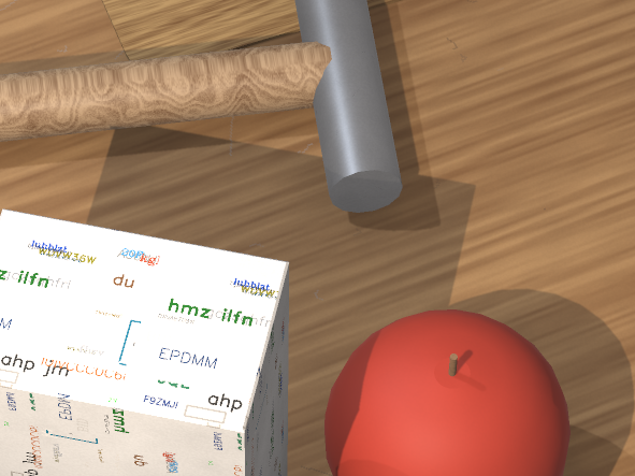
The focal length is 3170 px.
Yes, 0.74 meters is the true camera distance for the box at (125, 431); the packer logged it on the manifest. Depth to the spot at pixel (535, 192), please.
0.912 meters.
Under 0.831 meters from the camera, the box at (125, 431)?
Yes.
